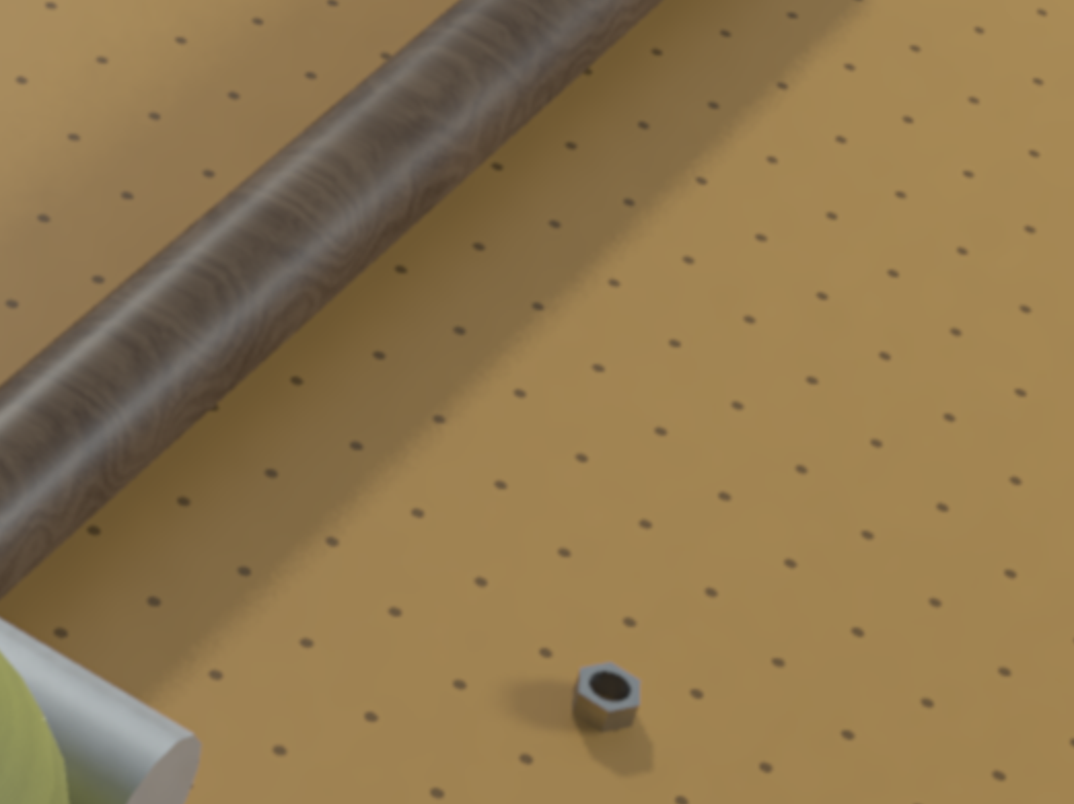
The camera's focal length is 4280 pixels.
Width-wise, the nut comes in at 10 mm.
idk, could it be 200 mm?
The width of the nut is 10 mm.
